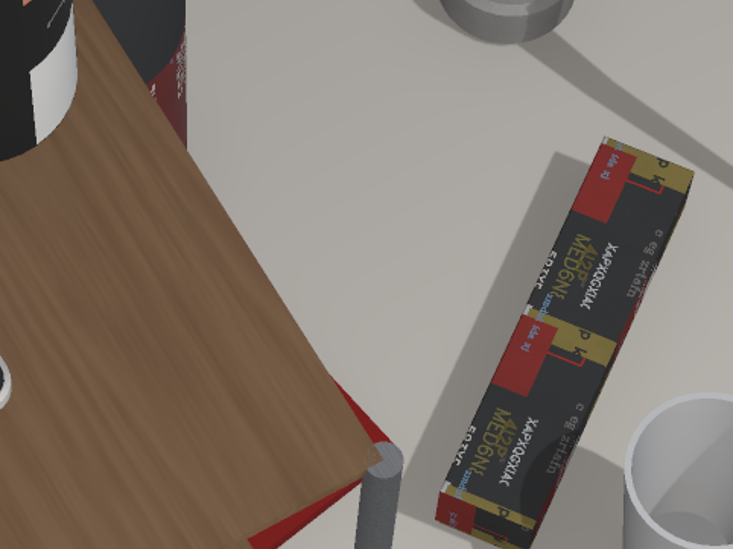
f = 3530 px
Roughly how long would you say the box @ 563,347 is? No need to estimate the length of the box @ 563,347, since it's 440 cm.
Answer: I think there's been a mix-up: it looks like 20 cm, not 440 cm.
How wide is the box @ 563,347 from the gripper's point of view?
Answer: Approx. 5 cm.
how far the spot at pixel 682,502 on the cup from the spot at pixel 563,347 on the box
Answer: Approx. 9 cm.
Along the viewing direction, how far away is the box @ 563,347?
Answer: Approx. 163 cm.
